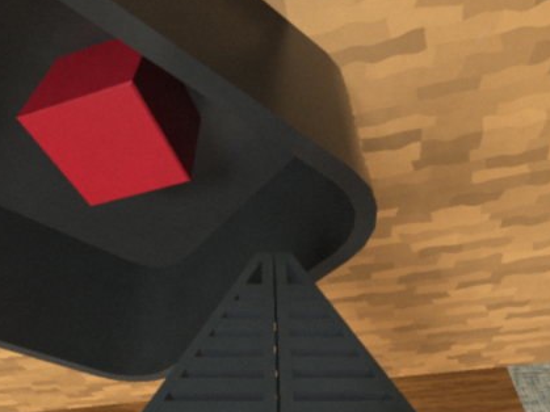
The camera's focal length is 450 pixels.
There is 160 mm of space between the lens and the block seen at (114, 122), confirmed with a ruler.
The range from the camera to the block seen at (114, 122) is 160 mm.
